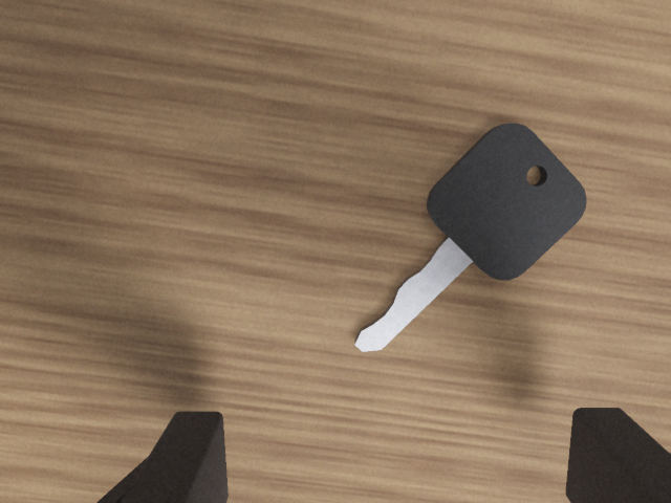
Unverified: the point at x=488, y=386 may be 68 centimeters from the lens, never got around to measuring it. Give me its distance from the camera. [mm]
106
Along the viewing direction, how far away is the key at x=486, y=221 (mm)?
96
